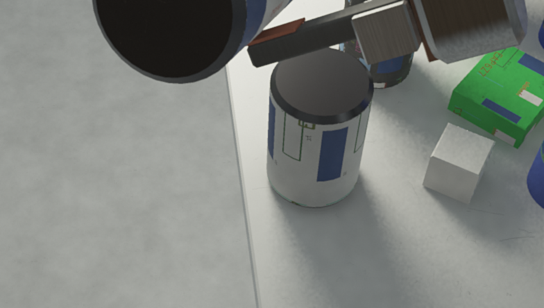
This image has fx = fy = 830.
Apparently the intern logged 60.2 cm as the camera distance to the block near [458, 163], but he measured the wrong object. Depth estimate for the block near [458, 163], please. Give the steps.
Physical size ≈ 4.0 cm
Edges: (433, 152), (482, 173)
Apparent size = sqrt((482 - 433)^2 + (173 - 152)^2) = 53 px
Distance from the camera = focal length * physical size / apparent size = 830 * 4.0 / 53 = 62.6 cm
